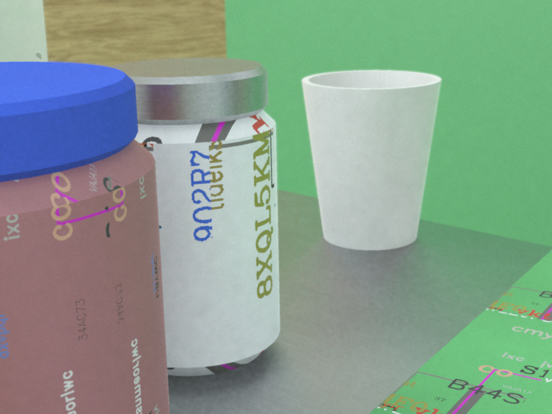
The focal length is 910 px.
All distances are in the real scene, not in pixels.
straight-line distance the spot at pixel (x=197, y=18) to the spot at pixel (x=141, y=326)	125 inches
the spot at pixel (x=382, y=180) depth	16.6 inches
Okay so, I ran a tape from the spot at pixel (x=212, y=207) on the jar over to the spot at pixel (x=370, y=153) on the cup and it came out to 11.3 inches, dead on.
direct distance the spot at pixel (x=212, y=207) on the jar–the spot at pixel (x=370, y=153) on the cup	11.3 inches
